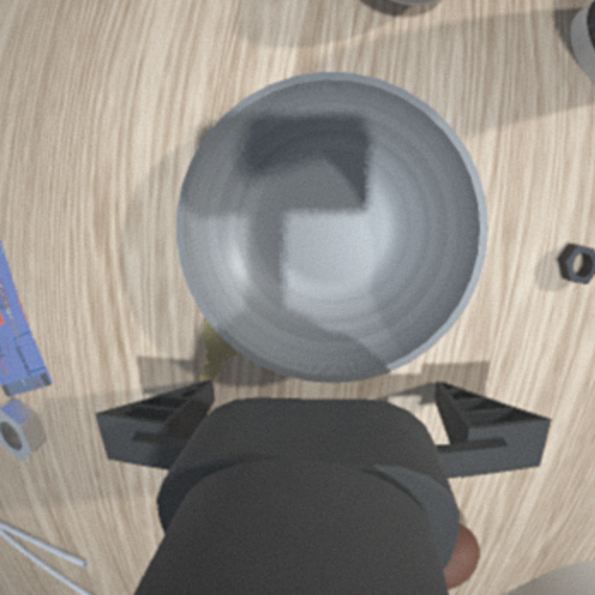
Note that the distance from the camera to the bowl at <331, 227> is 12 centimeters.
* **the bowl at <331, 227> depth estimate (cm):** 12
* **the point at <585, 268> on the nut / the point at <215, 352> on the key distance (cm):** 14
